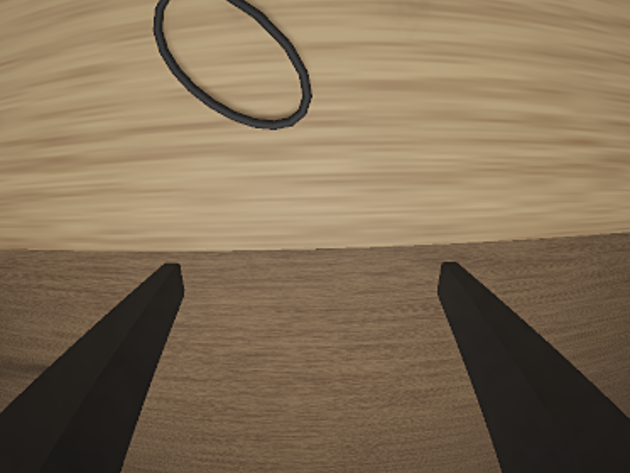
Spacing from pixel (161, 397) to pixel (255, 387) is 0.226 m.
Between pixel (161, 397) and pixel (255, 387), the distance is 0.226 m.
